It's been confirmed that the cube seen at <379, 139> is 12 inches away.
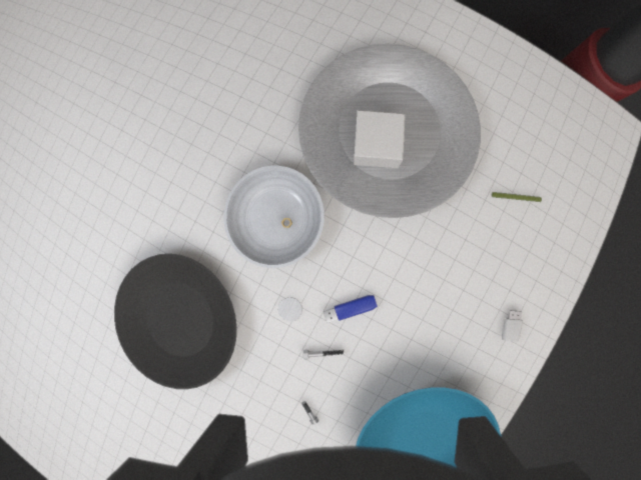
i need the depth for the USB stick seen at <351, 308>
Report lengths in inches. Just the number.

13.4

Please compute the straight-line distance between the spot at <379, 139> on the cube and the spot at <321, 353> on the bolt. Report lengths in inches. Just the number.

7.3

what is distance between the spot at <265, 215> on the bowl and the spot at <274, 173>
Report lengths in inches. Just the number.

1.5

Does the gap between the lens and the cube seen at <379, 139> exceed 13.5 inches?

no

